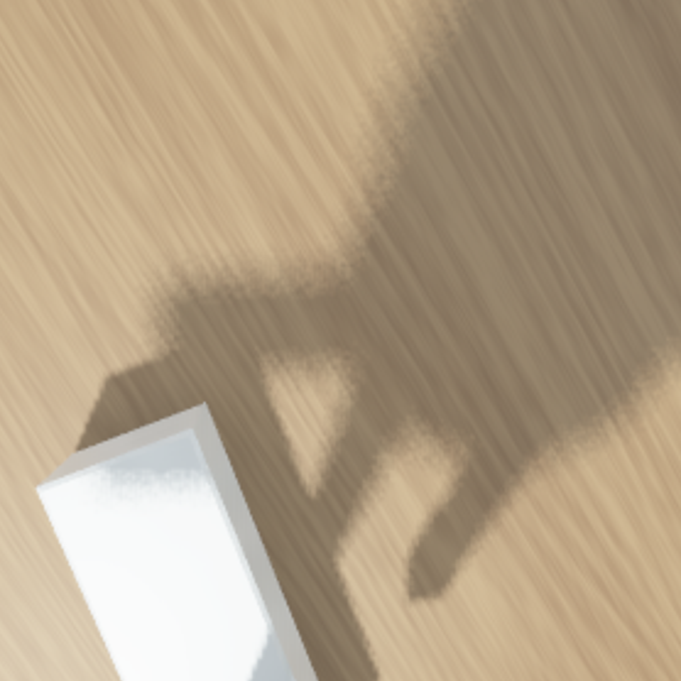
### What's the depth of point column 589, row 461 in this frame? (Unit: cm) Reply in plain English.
The camera is 21.1 cm from point column 589, row 461.

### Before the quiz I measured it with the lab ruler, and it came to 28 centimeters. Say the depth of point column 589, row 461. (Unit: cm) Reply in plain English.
No need to estimate: it's 28 cm.

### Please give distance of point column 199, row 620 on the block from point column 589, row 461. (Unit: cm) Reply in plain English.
12.4 cm

